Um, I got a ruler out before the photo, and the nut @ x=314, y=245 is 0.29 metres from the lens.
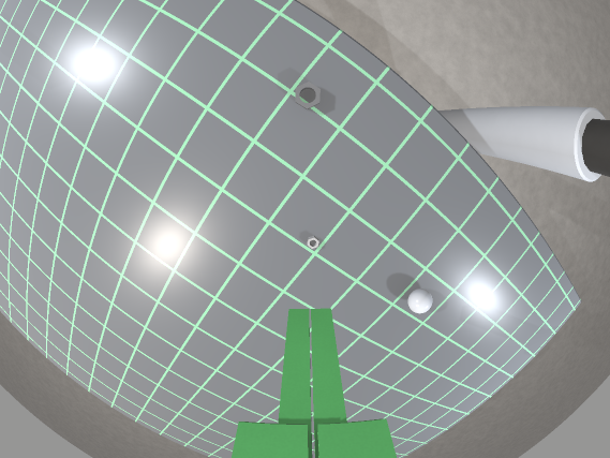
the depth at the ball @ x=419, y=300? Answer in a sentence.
The range from the camera to the ball @ x=419, y=300 is 0.289 metres.

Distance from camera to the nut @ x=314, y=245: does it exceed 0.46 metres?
no

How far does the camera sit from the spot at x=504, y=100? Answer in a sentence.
The distance from the camera to the spot at x=504, y=100 is 1.029 metres.

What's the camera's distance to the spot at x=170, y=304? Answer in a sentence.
Along the camera's viewing axis, the spot at x=170, y=304 is 0.32 metres out.

